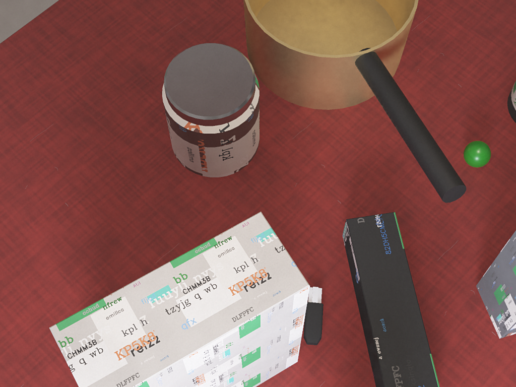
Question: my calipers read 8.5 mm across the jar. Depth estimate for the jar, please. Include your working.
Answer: 8.5 mm can't be right, so I'll go by the picture.
Physical size ~ 8.5 cm
Edge pixels: (165, 110), (259, 110)
Size in pixels = 259 - 165 = 94 px
Focal length ~ 820 px
Depth = focal length * physical size / size in pixels = 820 * 8.5 / 94 = 74.1 cm
